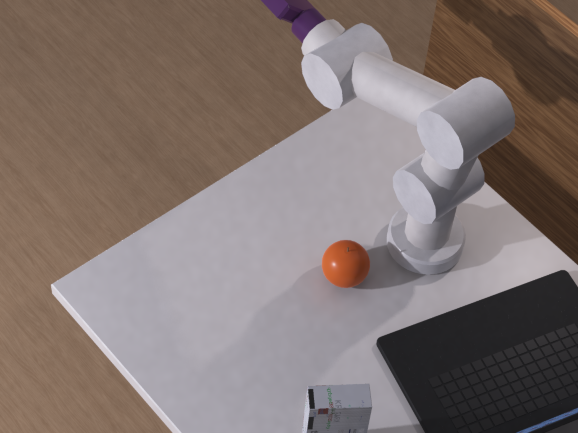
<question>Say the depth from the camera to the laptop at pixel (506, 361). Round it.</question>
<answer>Approx. 2.2 metres.</answer>
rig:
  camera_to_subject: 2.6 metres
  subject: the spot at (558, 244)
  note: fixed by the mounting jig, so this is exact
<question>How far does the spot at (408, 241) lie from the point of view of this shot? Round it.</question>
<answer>Approx. 2.3 metres.</answer>
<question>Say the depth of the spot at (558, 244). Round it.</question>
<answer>2.6 metres.</answer>
